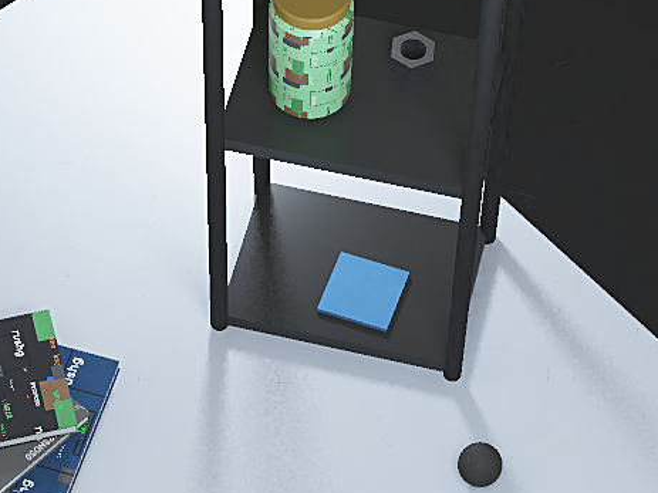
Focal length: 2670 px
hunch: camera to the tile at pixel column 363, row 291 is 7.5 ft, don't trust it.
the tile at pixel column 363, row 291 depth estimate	8.7 ft
